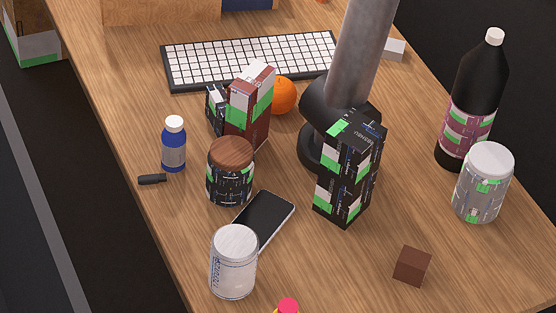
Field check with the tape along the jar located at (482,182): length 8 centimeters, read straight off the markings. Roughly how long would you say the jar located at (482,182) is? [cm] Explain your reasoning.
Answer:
Physical size = 8.0 cm (your figure)
So the length is 8.0 cm.
